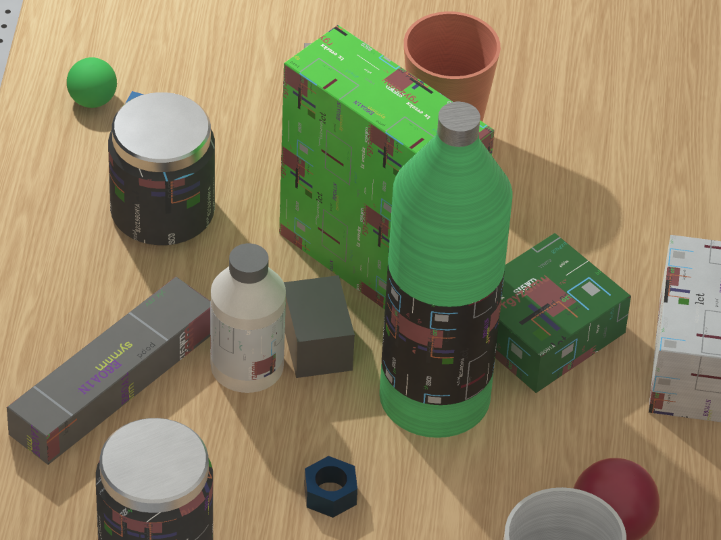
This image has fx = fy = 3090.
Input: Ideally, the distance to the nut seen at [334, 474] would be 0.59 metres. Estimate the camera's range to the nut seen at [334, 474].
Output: 2.37 metres
